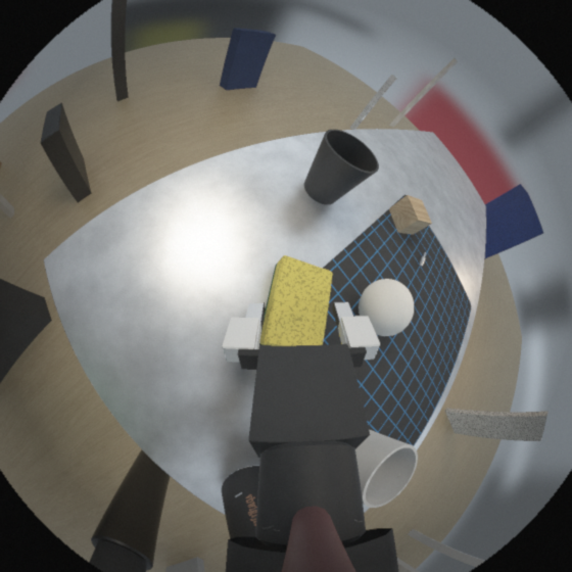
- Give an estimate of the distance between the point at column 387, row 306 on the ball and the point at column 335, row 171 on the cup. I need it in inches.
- About 6.3 inches.
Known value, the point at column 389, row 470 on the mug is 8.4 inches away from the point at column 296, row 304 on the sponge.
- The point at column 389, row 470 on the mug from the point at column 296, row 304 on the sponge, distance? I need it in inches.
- 8.4 inches.
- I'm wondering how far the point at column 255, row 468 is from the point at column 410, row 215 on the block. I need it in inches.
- About 16.3 inches.
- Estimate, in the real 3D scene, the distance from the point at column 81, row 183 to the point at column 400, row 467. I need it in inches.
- About 55.2 inches.
